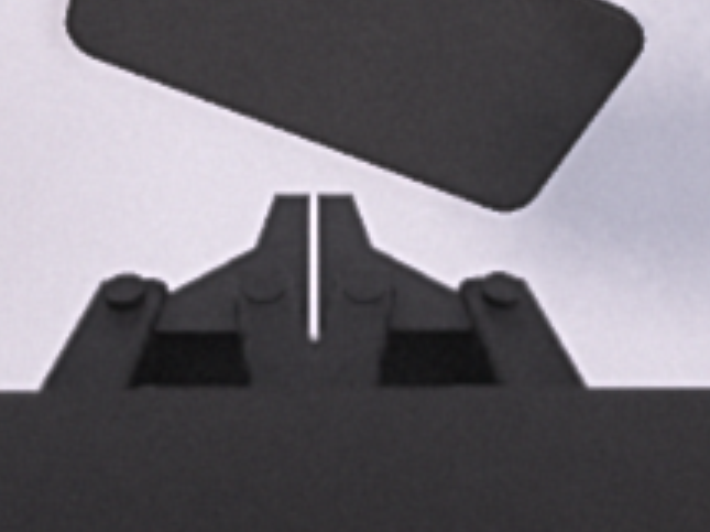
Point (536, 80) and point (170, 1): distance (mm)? That's roughly 103 millimeters.
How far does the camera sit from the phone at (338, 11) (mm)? 184 millimeters.
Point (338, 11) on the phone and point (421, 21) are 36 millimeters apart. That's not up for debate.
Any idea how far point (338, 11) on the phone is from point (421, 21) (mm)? 36 millimeters, going by the figure you gave.
